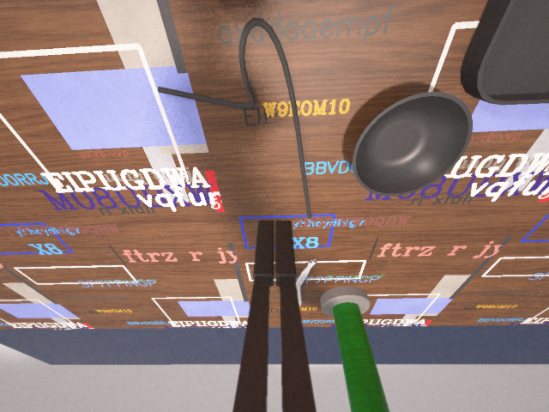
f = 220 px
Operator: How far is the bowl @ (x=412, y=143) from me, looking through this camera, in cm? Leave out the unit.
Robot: 21.6
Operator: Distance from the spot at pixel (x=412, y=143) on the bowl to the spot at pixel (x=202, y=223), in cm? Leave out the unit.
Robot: 26.2
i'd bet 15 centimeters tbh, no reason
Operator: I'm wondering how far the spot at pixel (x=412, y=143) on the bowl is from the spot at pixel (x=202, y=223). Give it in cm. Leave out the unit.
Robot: 26.2
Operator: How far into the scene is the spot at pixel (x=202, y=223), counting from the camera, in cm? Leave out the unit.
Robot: 29.6
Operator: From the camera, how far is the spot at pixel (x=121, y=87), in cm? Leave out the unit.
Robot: 19
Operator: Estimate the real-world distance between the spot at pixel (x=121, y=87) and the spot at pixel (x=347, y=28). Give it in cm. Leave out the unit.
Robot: 19.3
